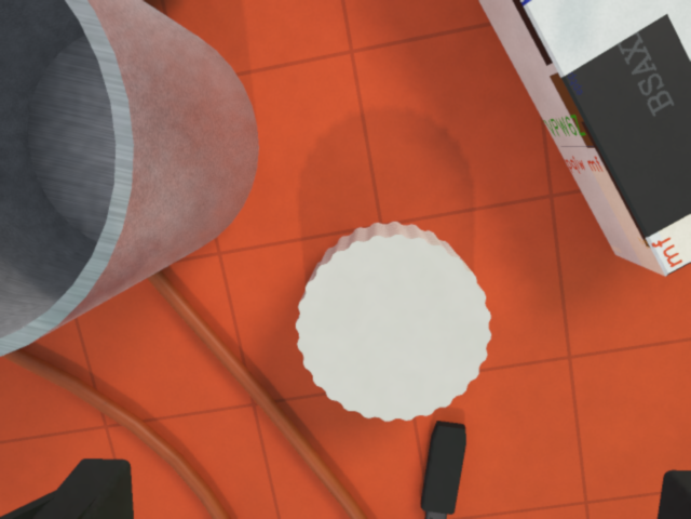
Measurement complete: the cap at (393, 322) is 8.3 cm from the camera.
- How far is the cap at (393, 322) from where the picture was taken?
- 8.3 cm
